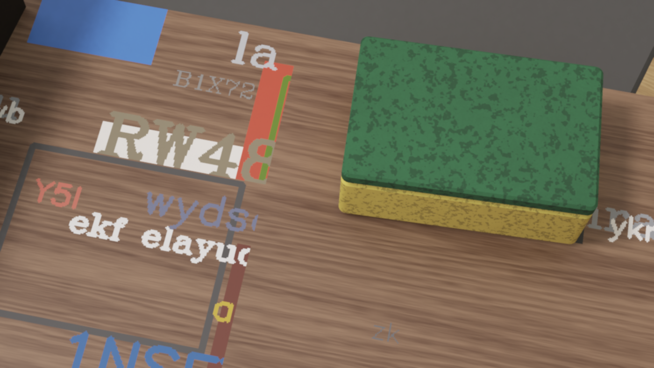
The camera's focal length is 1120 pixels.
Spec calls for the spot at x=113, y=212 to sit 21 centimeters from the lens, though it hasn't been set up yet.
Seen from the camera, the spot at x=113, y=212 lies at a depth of 39.8 centimeters.
